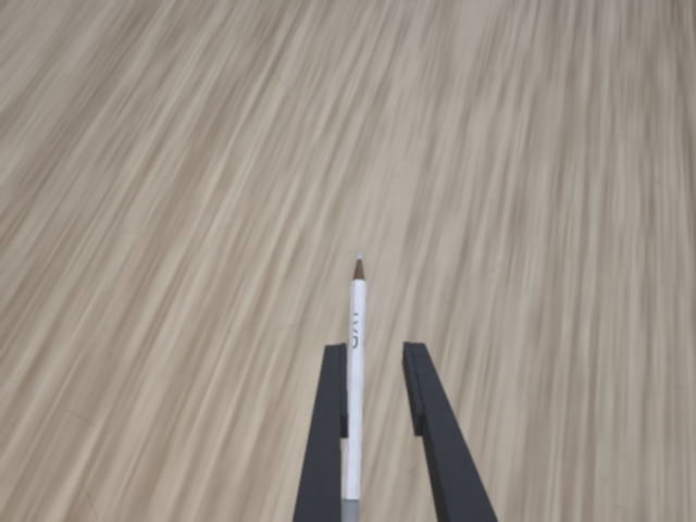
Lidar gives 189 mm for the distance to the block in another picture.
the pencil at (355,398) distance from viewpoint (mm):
210
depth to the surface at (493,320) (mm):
238
